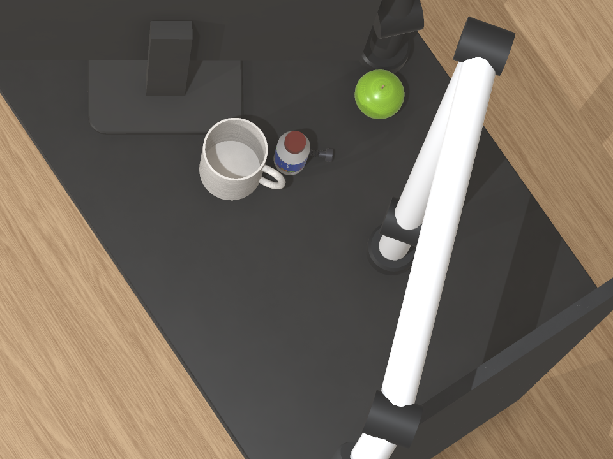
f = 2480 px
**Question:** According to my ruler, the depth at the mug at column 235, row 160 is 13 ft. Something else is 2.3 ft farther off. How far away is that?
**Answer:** 15.3 ft

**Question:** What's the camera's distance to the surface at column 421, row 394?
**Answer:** 12.8 ft

